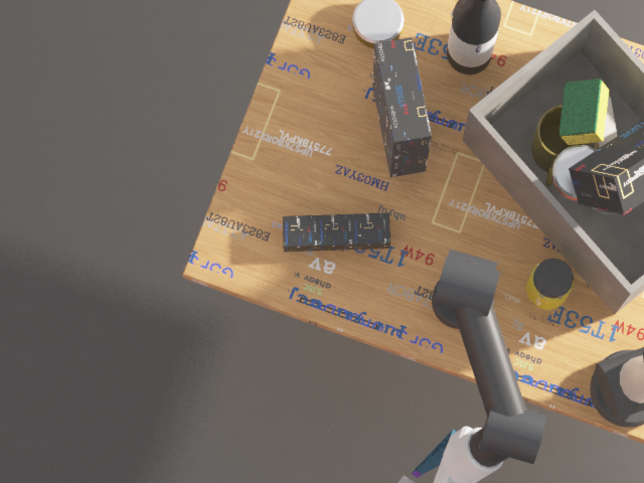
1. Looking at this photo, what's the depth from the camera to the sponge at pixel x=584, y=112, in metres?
2.87
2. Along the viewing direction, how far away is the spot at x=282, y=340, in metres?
3.73
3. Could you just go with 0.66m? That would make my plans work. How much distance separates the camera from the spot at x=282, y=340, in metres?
3.73
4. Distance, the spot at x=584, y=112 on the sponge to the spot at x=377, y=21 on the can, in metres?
0.4
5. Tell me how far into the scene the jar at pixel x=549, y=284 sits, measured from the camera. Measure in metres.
2.89
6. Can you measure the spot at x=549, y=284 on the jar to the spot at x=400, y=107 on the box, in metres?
0.36
